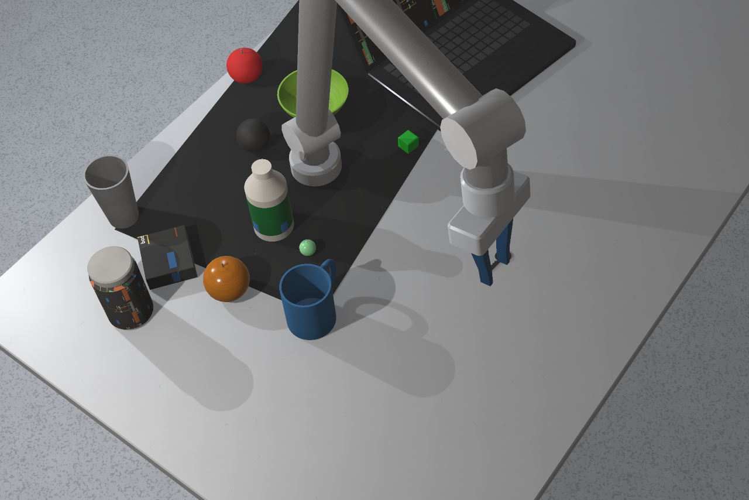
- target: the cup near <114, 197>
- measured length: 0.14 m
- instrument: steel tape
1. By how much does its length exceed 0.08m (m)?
0.06m
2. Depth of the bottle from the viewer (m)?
1.81m
